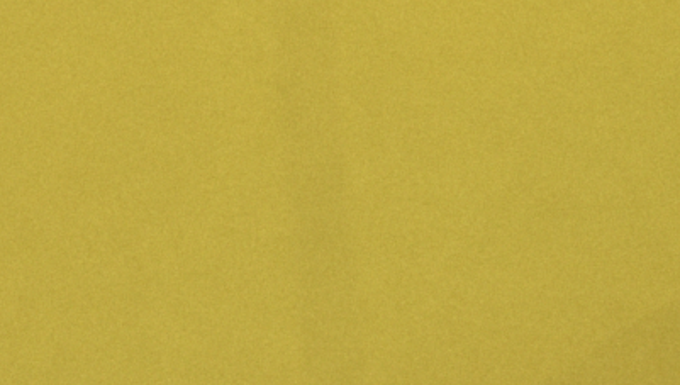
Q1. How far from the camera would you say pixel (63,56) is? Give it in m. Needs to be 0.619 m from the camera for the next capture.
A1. Its depth is about 0.864 m.

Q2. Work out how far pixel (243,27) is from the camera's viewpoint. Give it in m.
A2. I'd estimate 0.908 m.

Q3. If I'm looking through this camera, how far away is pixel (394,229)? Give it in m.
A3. 0.979 m.

